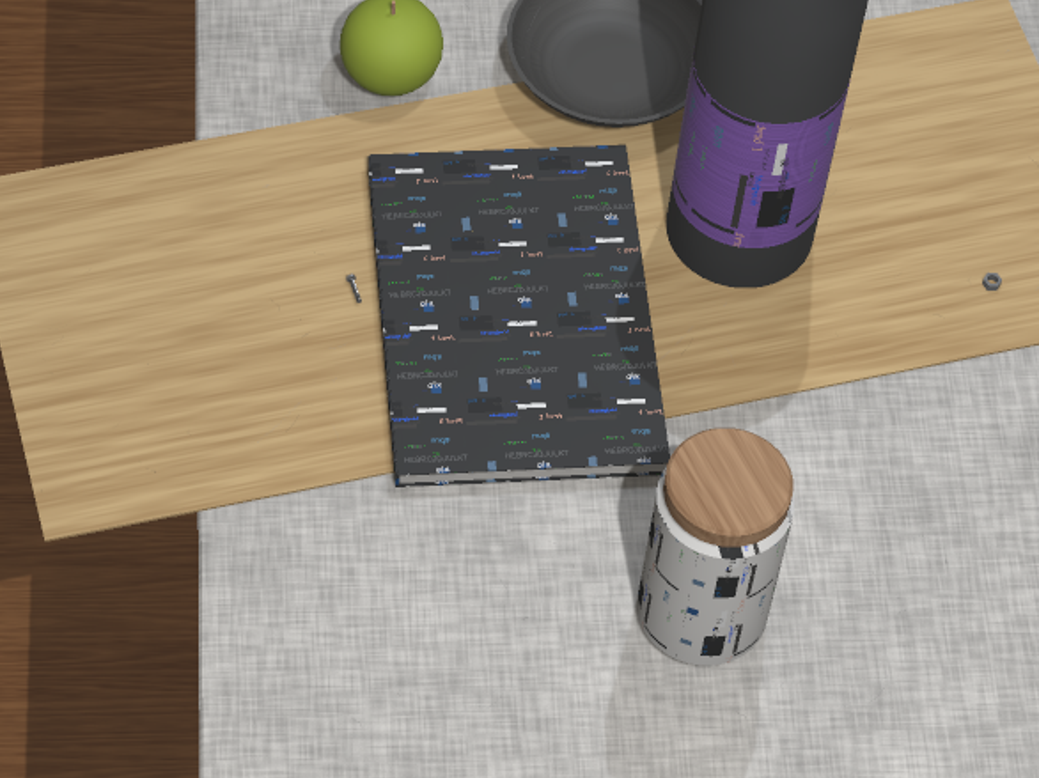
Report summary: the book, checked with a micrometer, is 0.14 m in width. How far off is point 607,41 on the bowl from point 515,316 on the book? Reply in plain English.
I get 0.2 m.
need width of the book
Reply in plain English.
0.14 m wide.
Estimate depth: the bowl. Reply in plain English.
The depth is 1.85 m.
